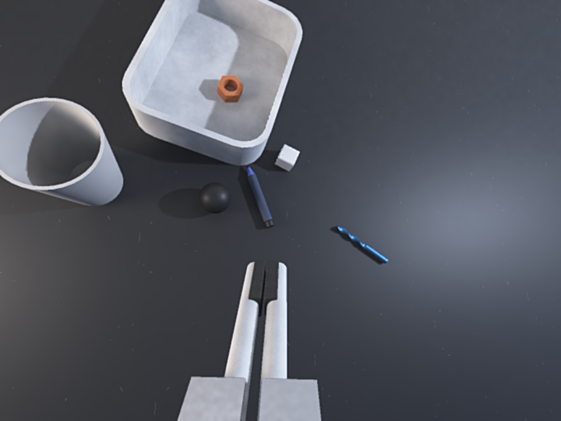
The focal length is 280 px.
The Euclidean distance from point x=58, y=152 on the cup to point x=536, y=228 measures 73.2 centimeters.
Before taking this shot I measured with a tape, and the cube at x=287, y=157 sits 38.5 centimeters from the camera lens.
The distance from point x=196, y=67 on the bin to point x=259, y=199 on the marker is 21.8 centimeters.
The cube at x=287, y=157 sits 38.5 centimeters from the camera.
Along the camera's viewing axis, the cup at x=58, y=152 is 30.5 centimeters out.
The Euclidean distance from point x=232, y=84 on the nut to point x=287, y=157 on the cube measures 13.8 centimeters.
